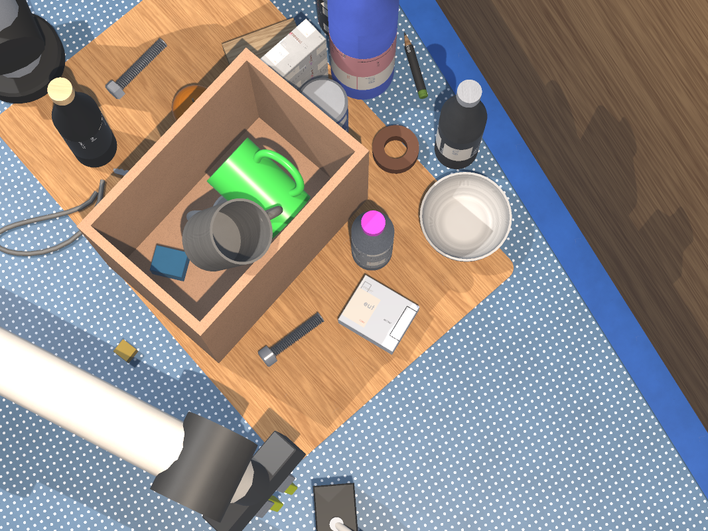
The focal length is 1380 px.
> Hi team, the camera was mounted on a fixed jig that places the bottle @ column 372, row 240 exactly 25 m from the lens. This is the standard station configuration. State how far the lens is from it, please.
It looks closer to 1.73 m, so I'd double-check that 25 m.
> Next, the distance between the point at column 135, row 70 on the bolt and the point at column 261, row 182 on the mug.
0.32 m.
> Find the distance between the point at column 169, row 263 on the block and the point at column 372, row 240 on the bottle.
0.29 m.
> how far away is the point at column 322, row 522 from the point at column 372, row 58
0.59 m.
